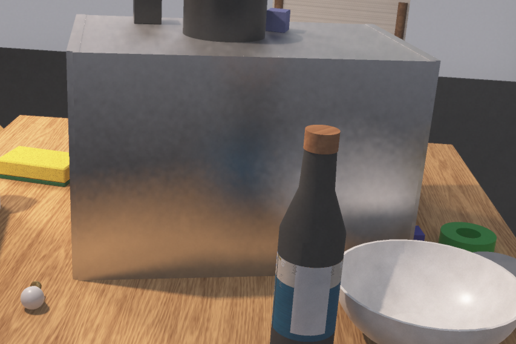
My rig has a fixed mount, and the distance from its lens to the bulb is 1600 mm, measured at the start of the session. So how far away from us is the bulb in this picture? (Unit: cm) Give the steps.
Depth = 160.0 cm (your figure)
So the depth is 160.0 cm.
